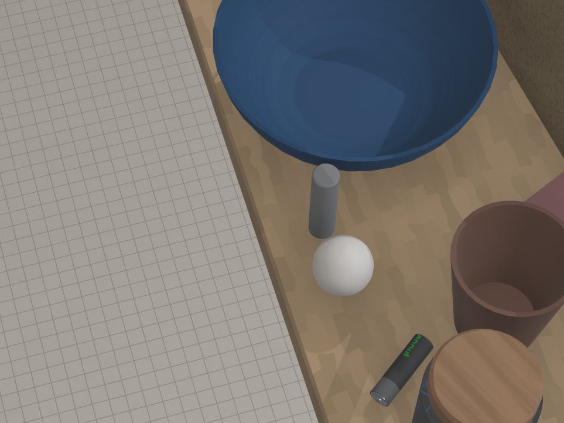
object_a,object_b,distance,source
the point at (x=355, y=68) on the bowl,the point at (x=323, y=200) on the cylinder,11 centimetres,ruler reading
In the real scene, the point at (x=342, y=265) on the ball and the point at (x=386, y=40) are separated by 15.2 centimetres, point to point.
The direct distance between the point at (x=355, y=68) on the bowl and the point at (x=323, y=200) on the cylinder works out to 11 centimetres.
